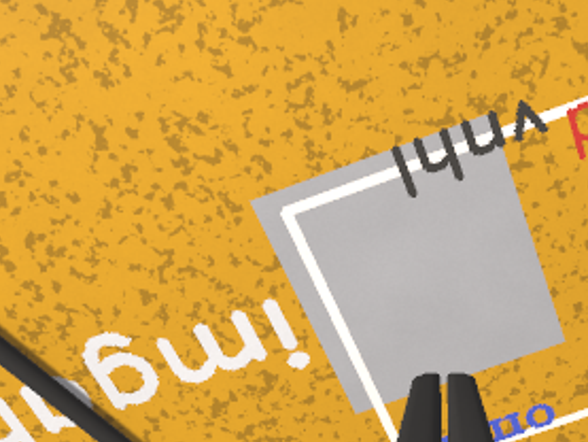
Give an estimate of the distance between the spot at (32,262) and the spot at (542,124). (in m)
0.117 m

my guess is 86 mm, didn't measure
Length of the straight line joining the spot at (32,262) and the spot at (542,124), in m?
0.117 m

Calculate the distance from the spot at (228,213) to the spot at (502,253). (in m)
0.063 m

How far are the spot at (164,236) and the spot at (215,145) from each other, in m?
0.025 m

